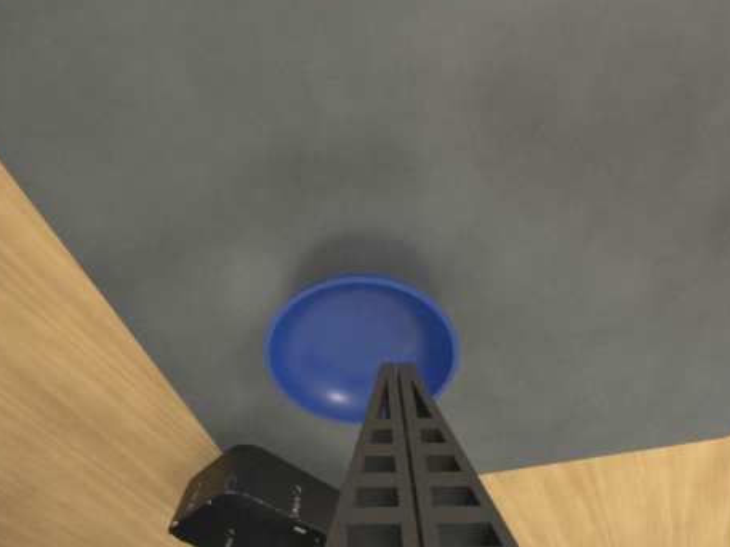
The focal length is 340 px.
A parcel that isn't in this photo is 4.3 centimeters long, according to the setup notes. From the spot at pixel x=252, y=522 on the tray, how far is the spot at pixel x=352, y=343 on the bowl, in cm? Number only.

22.3

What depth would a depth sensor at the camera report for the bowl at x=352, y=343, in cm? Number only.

20.2

